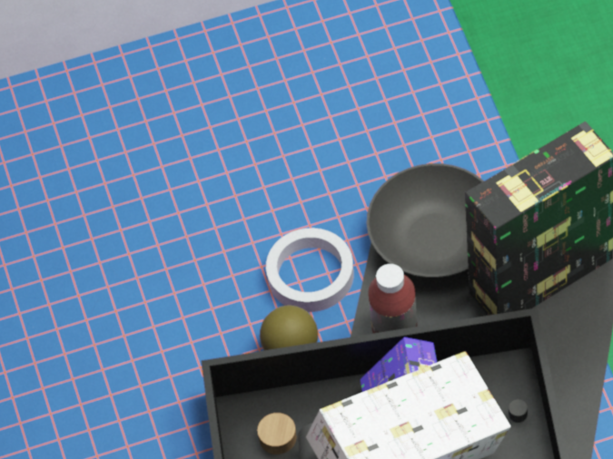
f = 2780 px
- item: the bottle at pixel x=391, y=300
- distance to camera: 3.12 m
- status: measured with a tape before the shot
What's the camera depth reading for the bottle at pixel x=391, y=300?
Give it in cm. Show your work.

Depth: about 312.0 cm (from the question)
So the depth is 312.0 cm.
